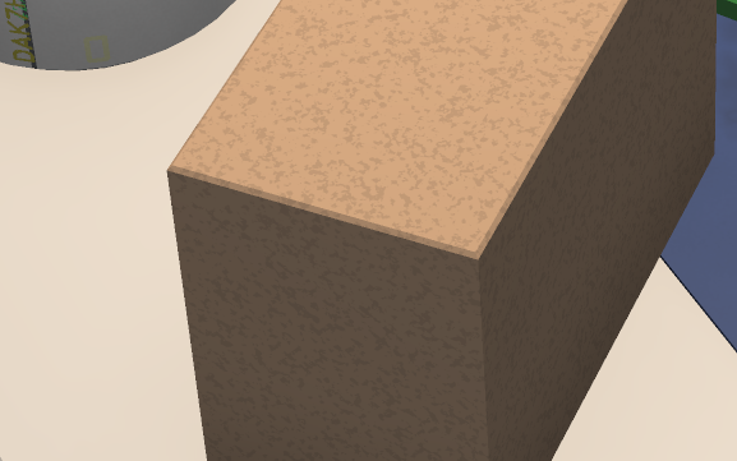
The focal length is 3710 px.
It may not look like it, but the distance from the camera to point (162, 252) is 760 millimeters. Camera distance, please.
760 millimeters

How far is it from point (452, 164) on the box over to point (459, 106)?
About 14 millimeters

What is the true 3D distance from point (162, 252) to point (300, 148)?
About 111 millimeters

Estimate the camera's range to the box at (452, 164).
About 650 millimeters

